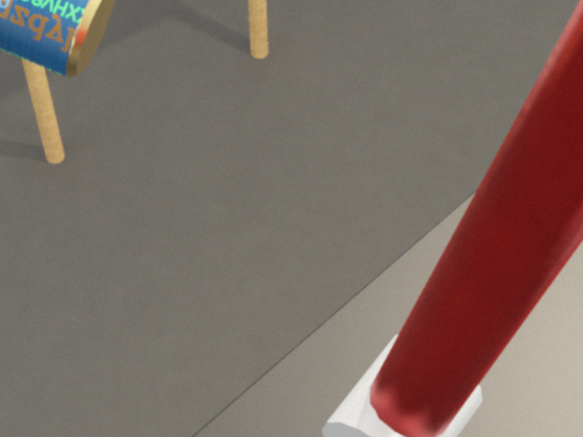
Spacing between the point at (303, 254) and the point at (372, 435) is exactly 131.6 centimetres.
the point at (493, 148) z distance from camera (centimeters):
230.3
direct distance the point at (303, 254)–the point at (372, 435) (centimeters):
131.6
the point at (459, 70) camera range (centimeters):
239.2
